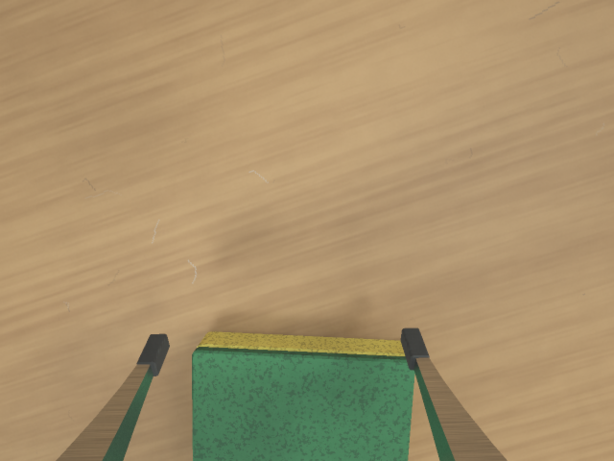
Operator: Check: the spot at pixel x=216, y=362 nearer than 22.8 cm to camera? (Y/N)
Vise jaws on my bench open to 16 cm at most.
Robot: Y
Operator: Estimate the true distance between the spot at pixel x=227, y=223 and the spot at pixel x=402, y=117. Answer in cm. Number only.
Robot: 10.7
